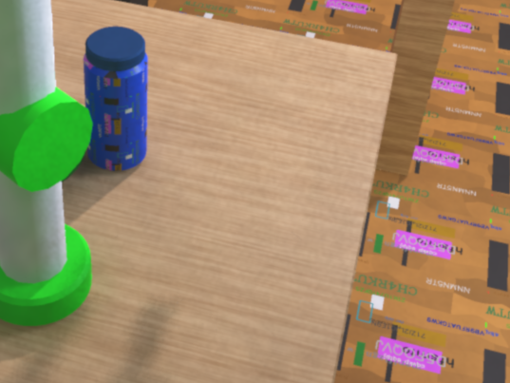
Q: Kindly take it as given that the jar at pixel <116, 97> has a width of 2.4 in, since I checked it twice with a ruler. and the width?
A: 2.4 in.
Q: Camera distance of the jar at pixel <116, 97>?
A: Roughly 34.5 in.
